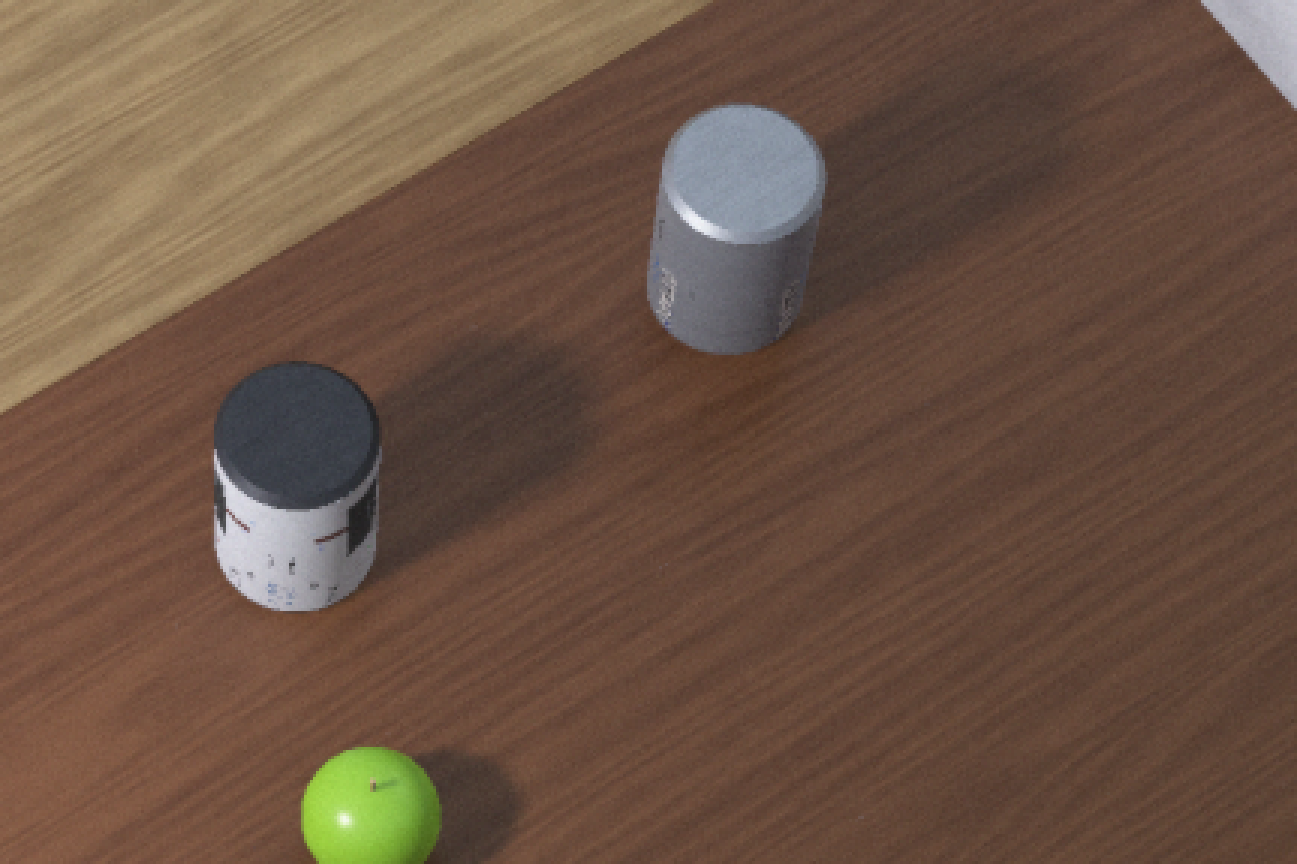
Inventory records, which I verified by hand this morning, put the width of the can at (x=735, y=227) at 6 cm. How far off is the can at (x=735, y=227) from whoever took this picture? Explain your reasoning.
Physical span ≈ 6.0 cm (given)
Edges: (657, 216), (814, 242)
Span in the image = sqrt((814 - 657)^2 + (242 - 216)^2) = 159 px
Focal length ≈ 4970 px
Depth = focal length * physical span / span in the image = 4970 * 6.0 / 159 = 187.5 cm
